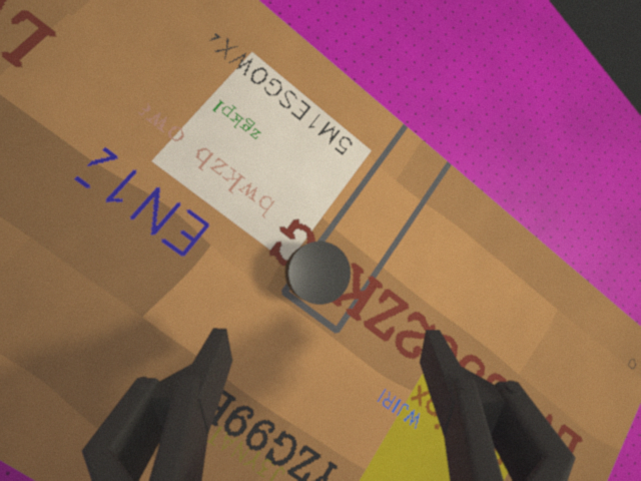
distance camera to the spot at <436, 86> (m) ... 0.214
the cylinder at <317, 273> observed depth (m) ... 0.164
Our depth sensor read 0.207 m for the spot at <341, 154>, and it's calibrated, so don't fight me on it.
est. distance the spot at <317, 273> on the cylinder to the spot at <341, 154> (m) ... 0.081
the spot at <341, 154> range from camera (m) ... 0.207
